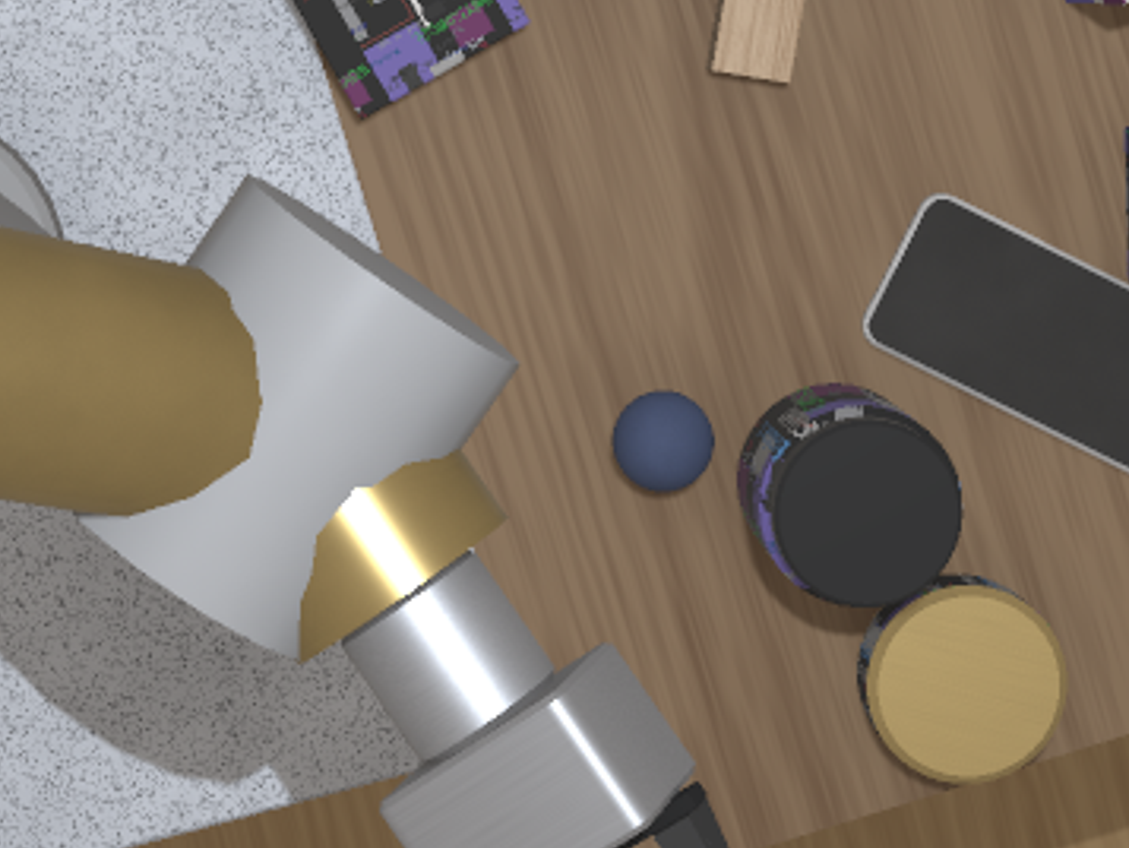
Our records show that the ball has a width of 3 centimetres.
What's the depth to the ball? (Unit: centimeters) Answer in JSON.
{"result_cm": 100}
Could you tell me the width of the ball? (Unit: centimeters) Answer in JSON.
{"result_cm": 3}
